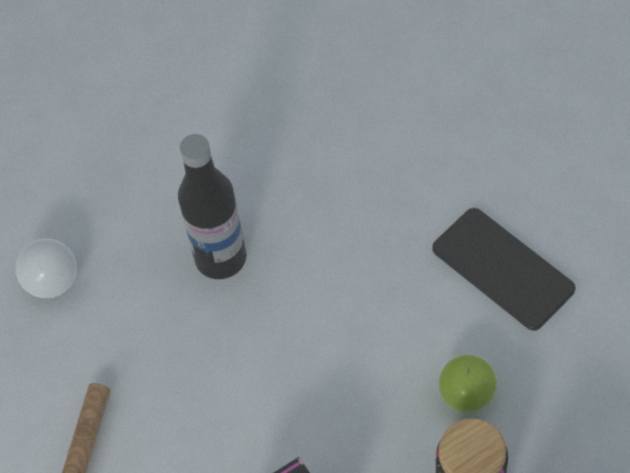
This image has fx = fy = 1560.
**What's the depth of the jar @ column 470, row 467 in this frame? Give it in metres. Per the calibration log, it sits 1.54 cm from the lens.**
1.54 cm can't be right. It looks like about 1.54 m.

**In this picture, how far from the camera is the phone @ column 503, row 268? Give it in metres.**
around 1.76 m

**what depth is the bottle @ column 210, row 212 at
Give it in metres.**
around 1.66 m

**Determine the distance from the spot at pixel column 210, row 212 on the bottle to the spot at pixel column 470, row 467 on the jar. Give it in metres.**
around 0.38 m

